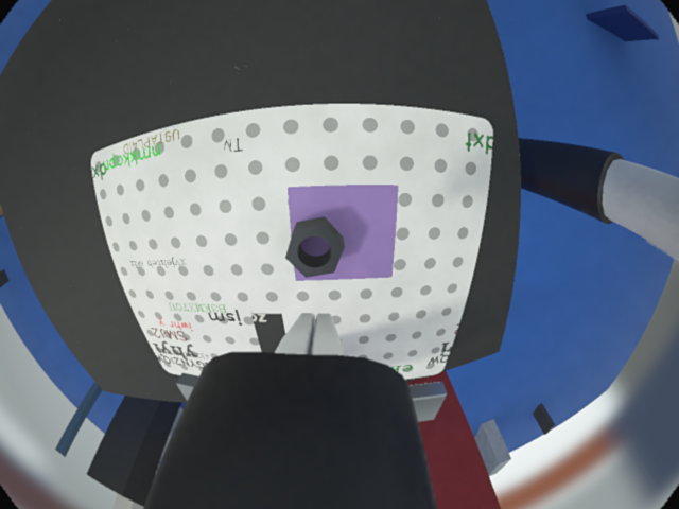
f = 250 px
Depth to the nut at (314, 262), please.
7.7 inches.
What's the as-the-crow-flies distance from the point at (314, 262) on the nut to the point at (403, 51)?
7 inches.
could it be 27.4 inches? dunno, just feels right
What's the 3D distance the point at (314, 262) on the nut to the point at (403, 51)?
7 inches.
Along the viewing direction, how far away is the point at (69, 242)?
7.3 inches.
